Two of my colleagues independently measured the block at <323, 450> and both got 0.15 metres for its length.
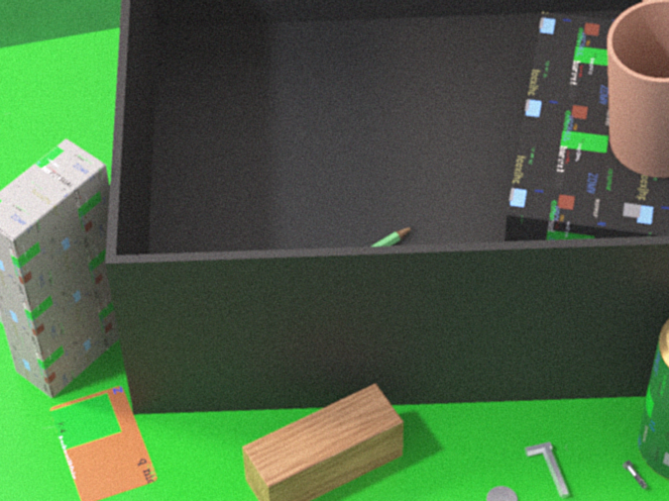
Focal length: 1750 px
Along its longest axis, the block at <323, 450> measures 0.15 metres.
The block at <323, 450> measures 0.072 metres across.
